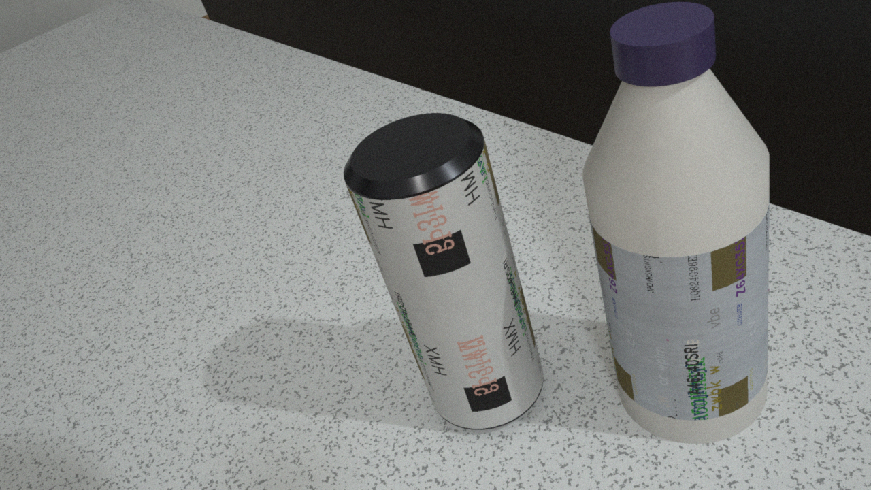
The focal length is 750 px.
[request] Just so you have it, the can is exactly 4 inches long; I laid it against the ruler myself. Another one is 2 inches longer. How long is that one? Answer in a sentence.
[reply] Going by the figure you gave, it's 6 inches.
